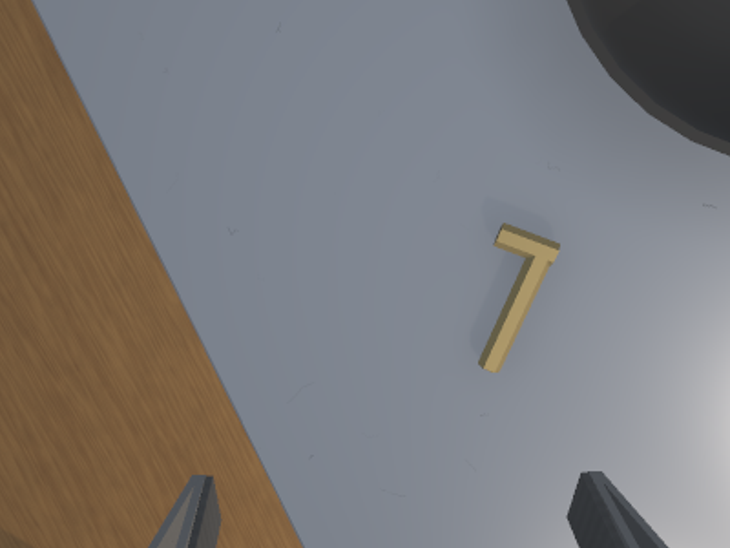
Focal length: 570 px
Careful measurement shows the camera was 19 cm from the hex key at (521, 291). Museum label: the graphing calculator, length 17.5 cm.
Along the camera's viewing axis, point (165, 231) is 21.4 cm out.
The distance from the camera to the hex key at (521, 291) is 19 cm.
